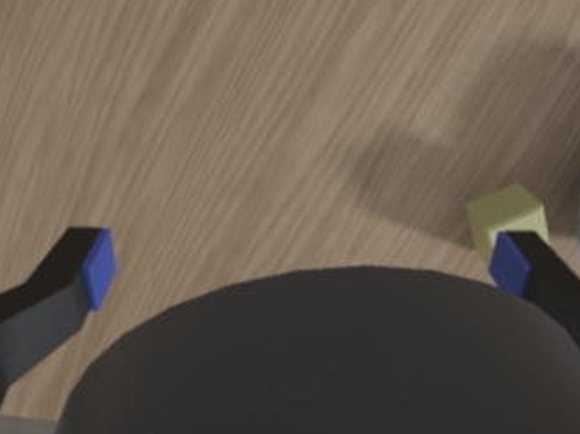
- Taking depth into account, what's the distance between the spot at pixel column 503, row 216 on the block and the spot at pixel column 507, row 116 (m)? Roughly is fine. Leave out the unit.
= 0.04
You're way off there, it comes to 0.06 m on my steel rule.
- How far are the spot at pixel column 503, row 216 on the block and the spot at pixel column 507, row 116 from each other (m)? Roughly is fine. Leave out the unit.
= 0.06
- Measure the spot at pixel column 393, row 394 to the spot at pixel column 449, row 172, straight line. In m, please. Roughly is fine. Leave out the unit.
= 0.28
